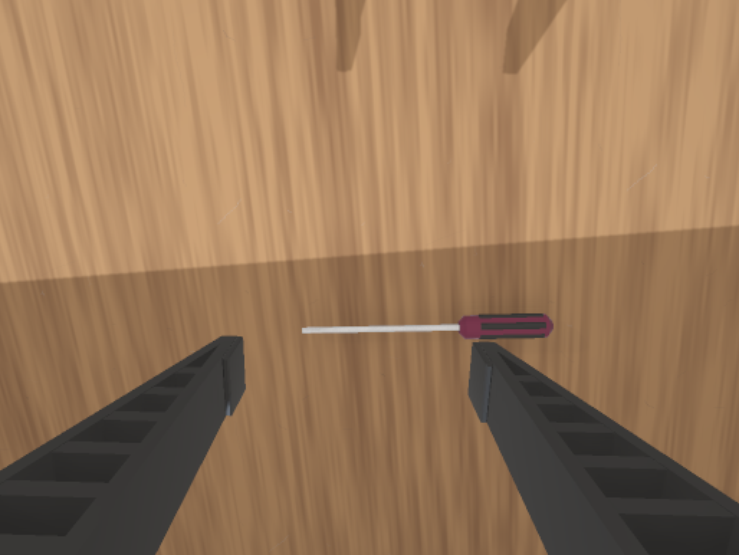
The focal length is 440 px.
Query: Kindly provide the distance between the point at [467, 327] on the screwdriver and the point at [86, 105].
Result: 21.8 cm
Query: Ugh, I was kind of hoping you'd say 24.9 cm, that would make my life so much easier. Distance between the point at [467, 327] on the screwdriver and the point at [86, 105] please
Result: 21.8 cm
